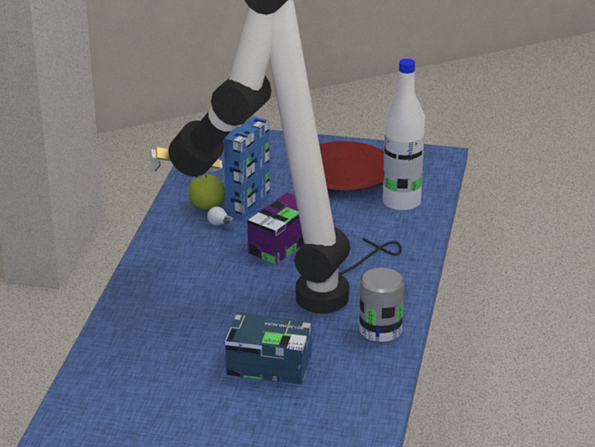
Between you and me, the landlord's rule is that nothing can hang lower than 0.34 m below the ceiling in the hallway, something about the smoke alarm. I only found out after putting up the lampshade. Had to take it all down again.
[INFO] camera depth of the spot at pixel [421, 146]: 2.91 m
